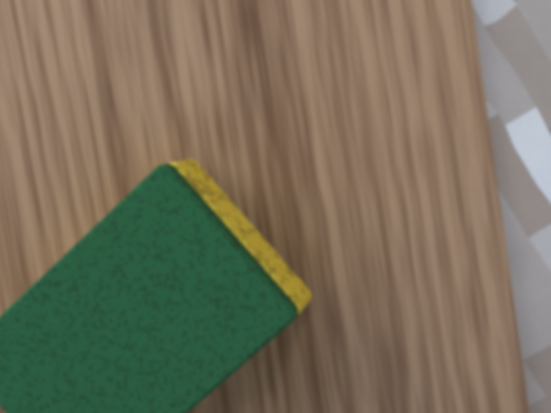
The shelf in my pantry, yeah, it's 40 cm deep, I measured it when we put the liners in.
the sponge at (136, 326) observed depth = 24 cm
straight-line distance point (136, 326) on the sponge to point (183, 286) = 2 cm
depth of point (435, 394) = 25 cm
